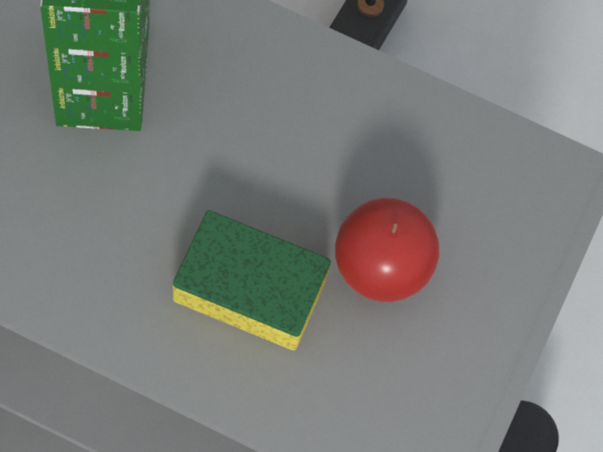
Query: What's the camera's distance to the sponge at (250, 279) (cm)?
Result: 107.7 cm
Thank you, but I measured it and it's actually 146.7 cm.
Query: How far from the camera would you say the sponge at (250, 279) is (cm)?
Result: 146.7 cm
